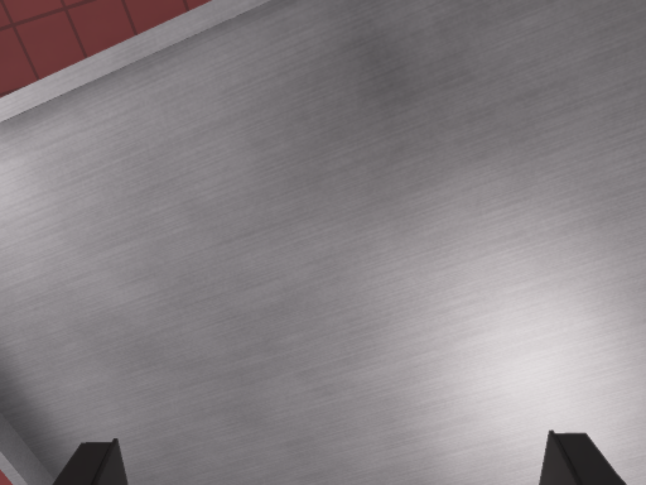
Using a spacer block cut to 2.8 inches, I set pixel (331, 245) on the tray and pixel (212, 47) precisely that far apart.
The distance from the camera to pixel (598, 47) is 6.3 inches.
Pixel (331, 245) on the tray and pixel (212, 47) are 2.8 inches apart.
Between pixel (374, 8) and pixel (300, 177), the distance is 2.1 inches.
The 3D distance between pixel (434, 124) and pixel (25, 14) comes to 4.9 inches.
